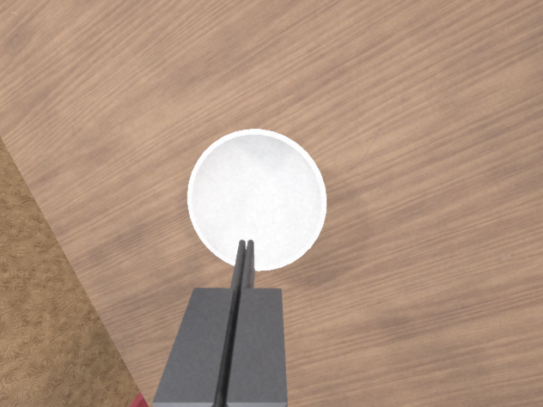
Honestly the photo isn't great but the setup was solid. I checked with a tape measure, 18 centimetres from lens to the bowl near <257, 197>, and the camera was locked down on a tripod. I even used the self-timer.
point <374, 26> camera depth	15 centimetres.
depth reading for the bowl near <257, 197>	18 centimetres.
